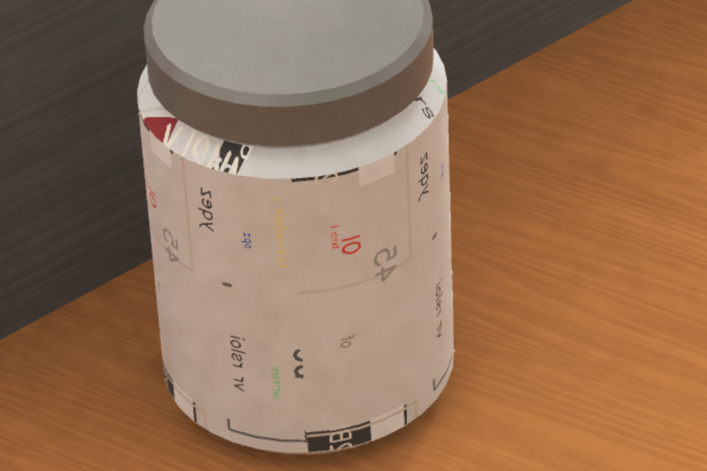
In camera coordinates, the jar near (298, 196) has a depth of 76 cm.
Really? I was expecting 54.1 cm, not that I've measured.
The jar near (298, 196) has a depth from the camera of 76 cm.
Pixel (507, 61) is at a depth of 94.3 cm.
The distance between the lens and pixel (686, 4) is 96.6 cm.
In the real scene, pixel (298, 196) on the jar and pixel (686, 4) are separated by 24 cm, point to point.
